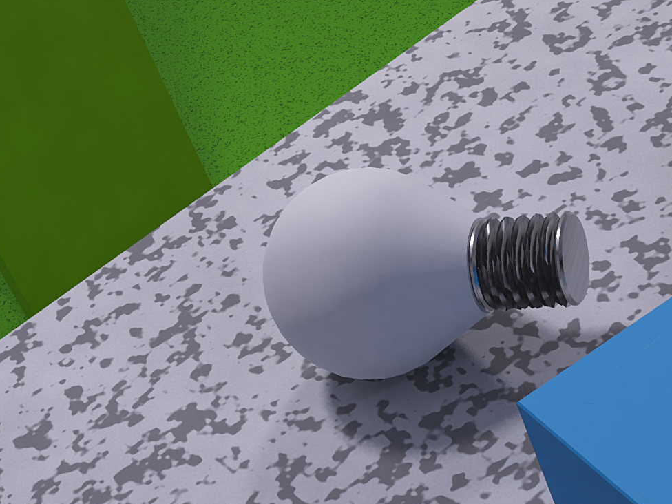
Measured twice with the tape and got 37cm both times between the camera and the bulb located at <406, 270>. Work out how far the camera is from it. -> 37cm
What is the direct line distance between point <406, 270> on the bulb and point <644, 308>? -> about 5cm
